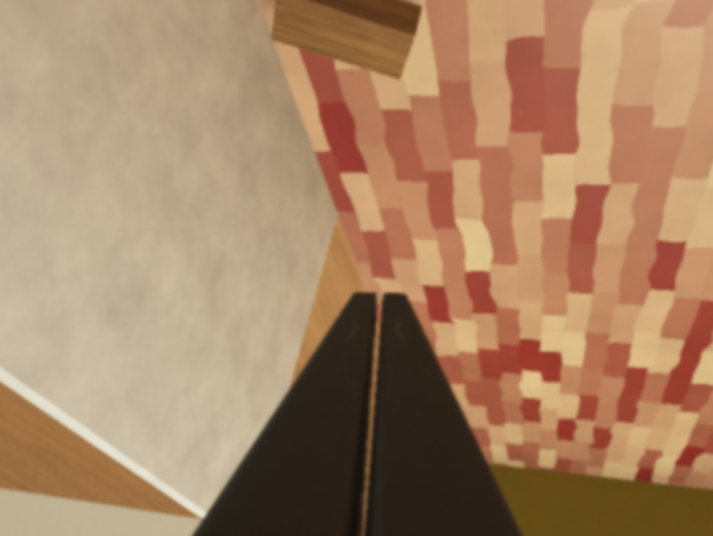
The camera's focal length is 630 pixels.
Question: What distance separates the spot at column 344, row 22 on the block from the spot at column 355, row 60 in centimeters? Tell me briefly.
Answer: Just about 2.2 centimeters.

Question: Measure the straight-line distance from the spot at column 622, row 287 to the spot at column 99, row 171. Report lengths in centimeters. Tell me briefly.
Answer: Looks like 43.1 centimeters.

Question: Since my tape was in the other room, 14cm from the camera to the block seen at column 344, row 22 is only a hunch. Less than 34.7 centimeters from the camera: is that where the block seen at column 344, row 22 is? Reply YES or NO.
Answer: YES

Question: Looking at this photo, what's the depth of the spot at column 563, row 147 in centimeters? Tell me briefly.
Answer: 35.3 centimeters or so.

